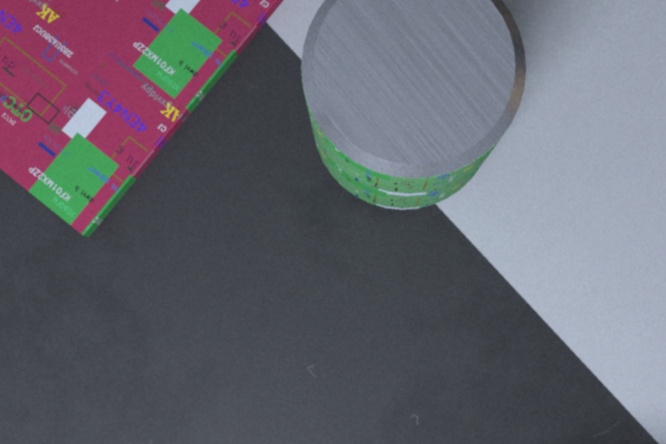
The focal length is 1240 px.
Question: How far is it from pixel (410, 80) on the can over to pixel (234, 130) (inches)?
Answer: 5.2in

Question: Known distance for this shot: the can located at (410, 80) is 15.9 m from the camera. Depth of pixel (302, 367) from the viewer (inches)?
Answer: 19.9in

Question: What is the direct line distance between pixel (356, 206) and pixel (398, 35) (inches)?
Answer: 4.8in

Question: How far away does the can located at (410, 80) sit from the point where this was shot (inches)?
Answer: I think there's been a mix-up: it looks like 15.9in, not 15.9 m.

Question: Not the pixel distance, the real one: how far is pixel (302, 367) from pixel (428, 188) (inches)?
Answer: 4.4in

